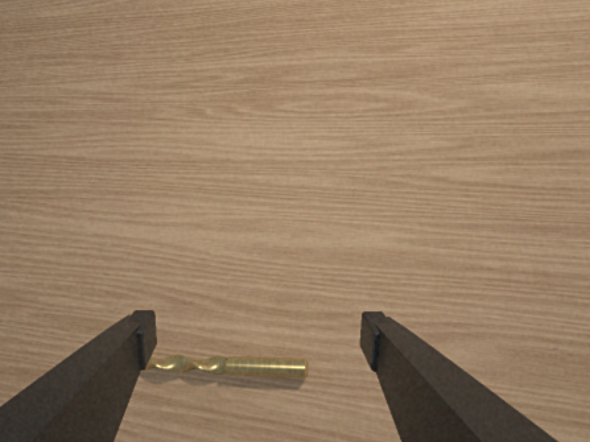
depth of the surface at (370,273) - 0.19 metres.
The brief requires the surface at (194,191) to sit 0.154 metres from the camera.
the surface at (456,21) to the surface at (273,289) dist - 0.202 metres.
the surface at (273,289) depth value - 0.192 metres.
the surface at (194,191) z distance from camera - 0.224 metres.
